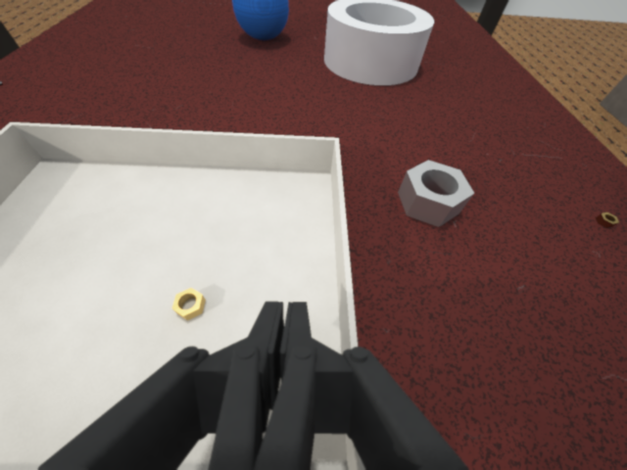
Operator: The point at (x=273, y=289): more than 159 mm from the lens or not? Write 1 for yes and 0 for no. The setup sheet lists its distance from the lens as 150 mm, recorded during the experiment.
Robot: 0
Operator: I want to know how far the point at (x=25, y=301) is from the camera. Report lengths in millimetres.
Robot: around 139 mm
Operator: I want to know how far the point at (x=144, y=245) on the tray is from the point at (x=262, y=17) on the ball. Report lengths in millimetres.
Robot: around 304 mm
